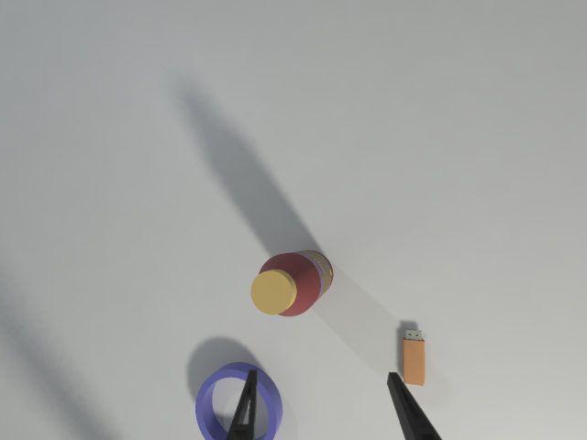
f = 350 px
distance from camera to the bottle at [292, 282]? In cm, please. around 24.3 cm
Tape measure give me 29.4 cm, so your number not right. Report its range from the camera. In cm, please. 29.4 cm
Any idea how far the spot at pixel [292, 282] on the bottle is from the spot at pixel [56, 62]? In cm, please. around 59.9 cm
